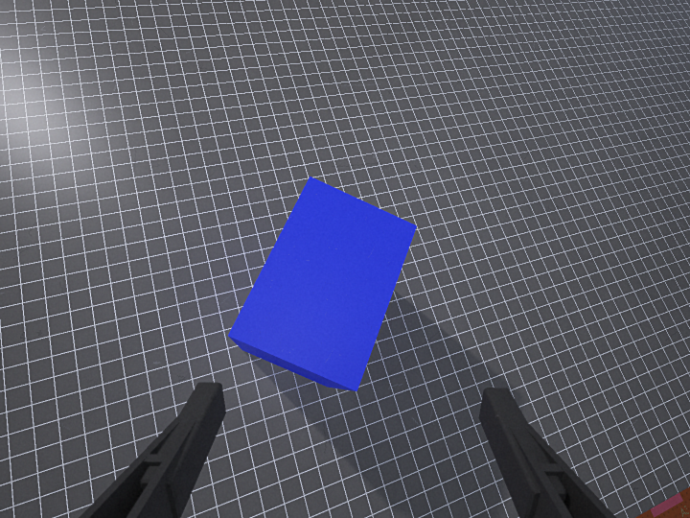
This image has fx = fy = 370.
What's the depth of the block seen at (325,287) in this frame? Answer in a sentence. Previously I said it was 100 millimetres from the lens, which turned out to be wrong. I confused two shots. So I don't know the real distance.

I'd estimate 173 millimetres.

